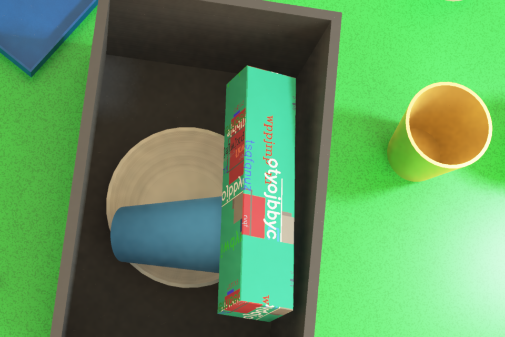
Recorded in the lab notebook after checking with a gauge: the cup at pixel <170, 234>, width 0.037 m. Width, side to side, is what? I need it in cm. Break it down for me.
Physical size = 3.7 cm (your figure)
No estimate is needed, so the answer is 3.7 cm.
